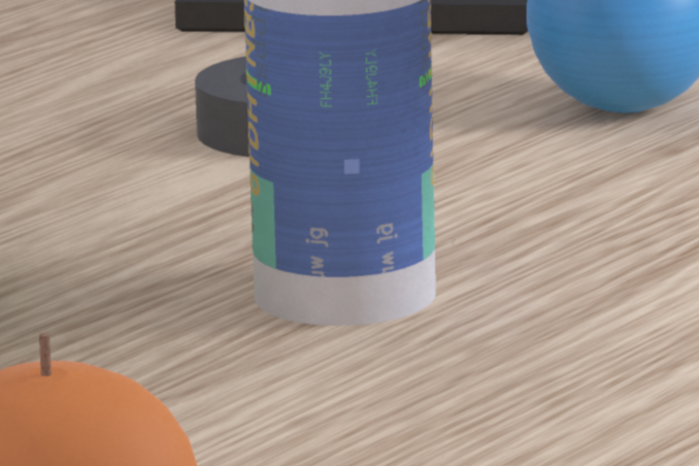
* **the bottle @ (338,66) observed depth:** 117.3 centimetres
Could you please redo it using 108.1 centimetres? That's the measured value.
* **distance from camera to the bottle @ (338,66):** 108.1 centimetres
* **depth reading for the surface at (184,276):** 114.6 centimetres
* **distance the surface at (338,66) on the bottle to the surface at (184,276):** 9.6 centimetres
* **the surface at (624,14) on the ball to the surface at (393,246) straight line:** 17.9 centimetres
